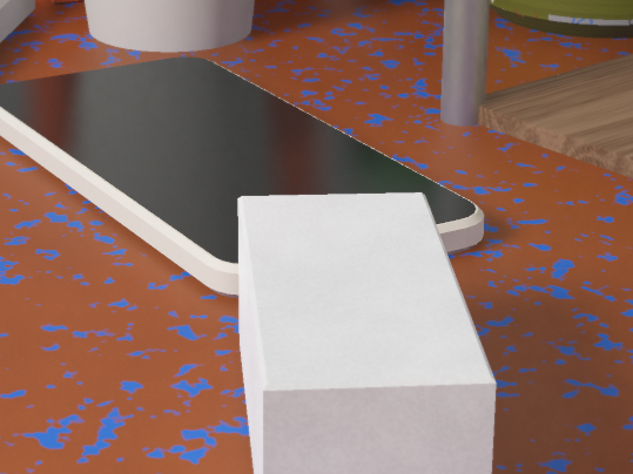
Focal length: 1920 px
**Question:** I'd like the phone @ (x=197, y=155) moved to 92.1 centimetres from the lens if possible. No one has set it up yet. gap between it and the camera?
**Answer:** Approximately 48.2 centimetres

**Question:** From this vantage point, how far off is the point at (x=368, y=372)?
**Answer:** Approximately 31.2 centimetres

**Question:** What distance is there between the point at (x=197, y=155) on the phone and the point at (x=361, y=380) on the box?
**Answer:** Approximately 18.2 centimetres

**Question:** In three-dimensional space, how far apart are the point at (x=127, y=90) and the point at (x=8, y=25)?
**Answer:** Approximately 8.7 centimetres

